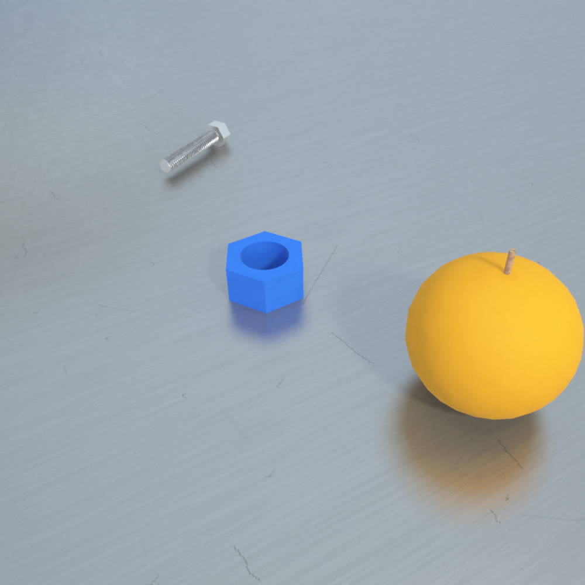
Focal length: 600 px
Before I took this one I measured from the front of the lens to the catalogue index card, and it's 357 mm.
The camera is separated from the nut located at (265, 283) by 290 mm.
